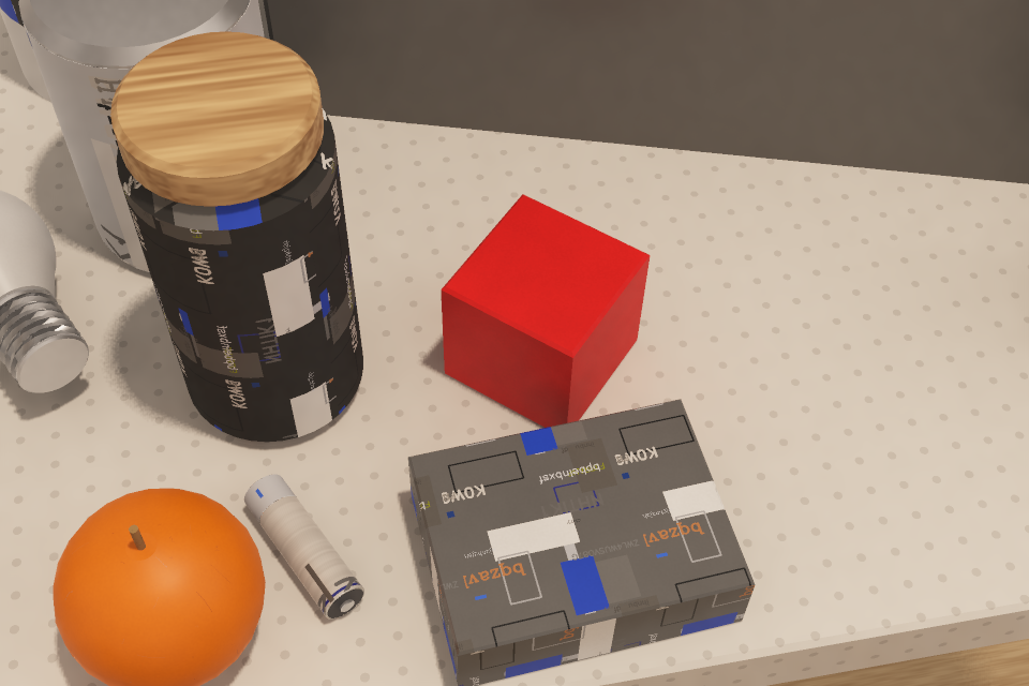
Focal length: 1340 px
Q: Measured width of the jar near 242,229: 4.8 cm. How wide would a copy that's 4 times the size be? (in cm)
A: That would be 19.2 cm.
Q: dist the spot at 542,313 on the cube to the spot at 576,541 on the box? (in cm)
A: I get 5.9 cm.
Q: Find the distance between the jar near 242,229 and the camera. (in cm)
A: Depth: 29.2 cm.
